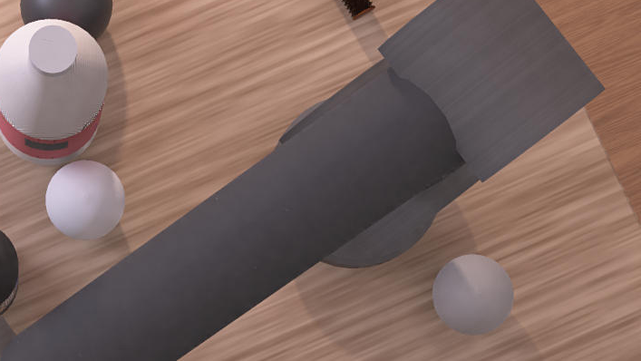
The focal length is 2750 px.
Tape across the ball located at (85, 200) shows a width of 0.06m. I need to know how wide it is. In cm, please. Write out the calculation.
Actual span ≈ 6.0 cm, as given
So the width is 6.0 cm.
